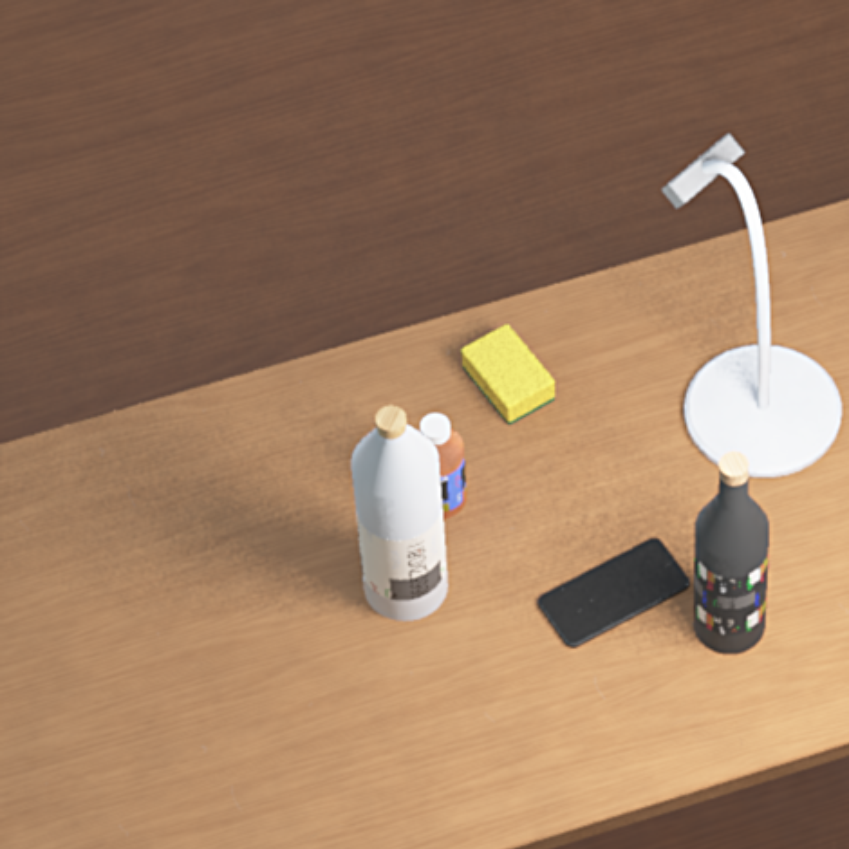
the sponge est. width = 7 centimeters.
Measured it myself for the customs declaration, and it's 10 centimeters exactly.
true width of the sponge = 10 centimeters.
